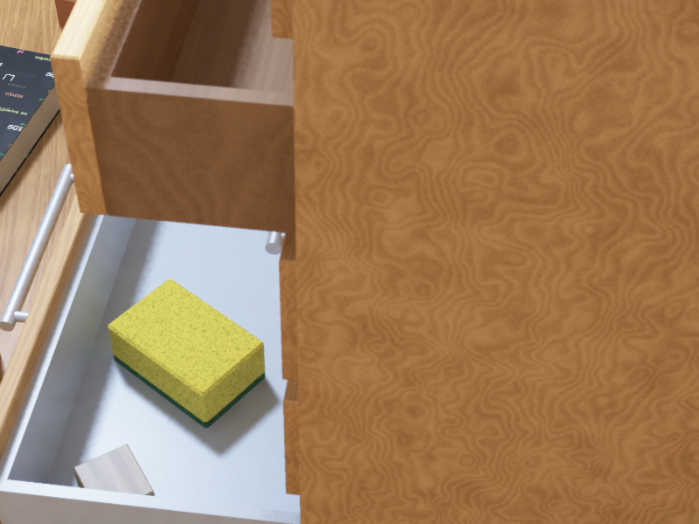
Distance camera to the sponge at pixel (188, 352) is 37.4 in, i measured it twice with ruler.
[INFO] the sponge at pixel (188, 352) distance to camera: 37.4 in
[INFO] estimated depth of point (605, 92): 19.3 in
